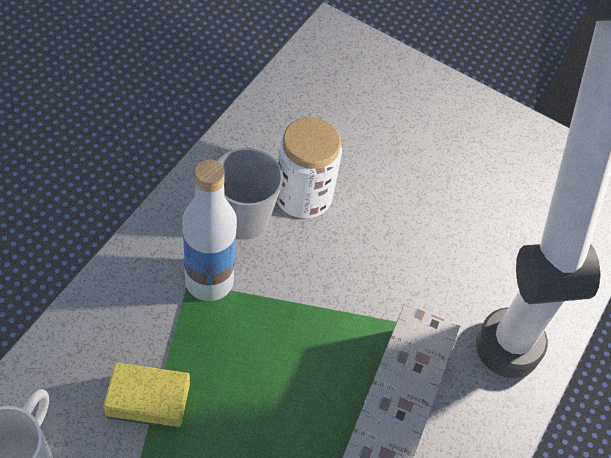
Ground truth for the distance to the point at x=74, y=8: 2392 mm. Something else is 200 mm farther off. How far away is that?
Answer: 2592 mm
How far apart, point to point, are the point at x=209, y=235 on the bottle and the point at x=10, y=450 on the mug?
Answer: 321 mm
